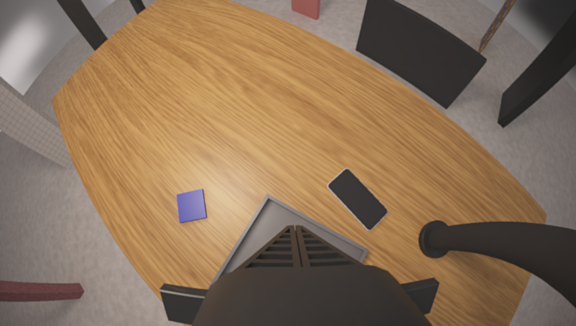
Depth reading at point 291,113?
The depth is 0.603 meters.
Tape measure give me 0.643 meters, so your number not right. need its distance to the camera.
The camera is 0.643 meters from point 291,113.
